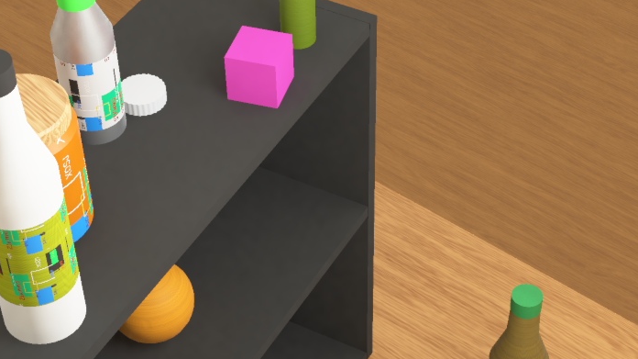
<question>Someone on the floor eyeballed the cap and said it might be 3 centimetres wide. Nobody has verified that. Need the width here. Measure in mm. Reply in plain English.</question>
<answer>The cap has a width of 36 millimetres.</answer>
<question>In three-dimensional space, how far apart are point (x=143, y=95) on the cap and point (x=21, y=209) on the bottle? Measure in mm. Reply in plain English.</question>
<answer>The Euclidean distance from point (x=143, y=95) on the cap to point (x=21, y=209) on the bottle measures 293 millimetres.</answer>
